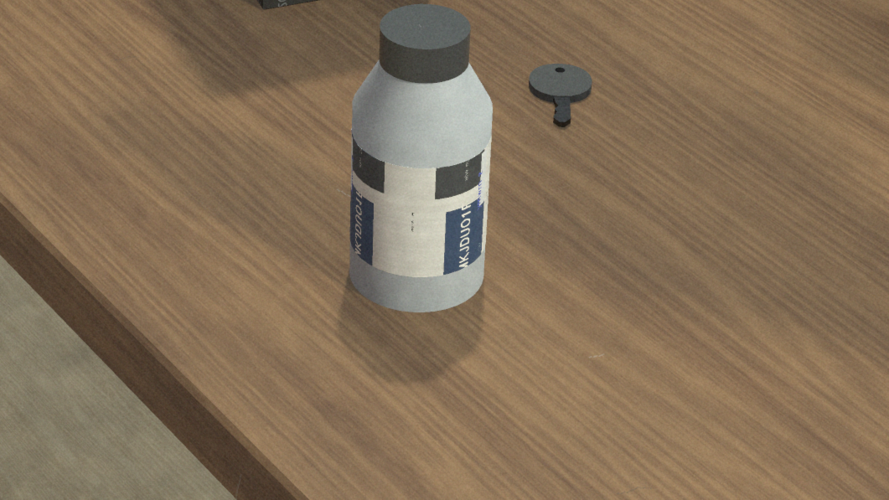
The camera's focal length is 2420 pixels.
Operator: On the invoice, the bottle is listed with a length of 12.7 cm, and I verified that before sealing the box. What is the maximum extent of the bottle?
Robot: 12.7 cm.
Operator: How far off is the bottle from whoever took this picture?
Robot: 95 cm.
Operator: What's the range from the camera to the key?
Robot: 112.9 cm.
